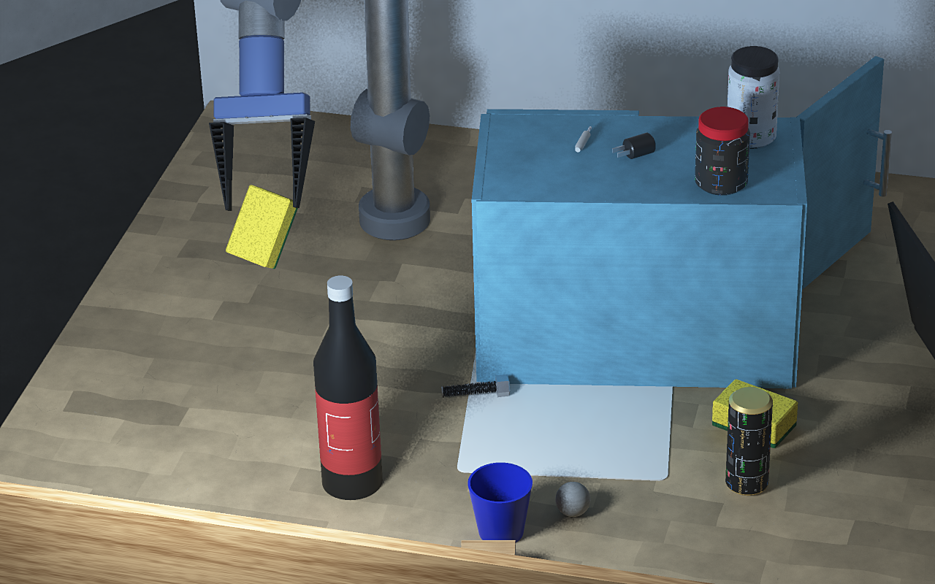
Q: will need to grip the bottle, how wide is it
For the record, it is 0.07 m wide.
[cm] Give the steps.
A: True span = 7.0 cm (from the question)
No estimate is needed, so the answer is 7.0 cm.
